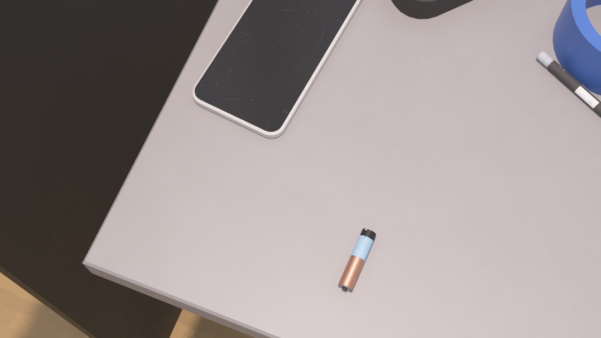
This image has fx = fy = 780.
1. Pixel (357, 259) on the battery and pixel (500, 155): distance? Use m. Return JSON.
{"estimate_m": 0.136}
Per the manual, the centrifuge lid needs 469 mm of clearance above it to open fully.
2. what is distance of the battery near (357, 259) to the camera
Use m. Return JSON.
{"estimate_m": 0.534}
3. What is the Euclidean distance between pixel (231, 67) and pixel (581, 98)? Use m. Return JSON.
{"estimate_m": 0.266}
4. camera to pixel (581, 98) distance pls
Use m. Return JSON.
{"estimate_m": 0.589}
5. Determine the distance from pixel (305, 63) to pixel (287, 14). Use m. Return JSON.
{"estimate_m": 0.047}
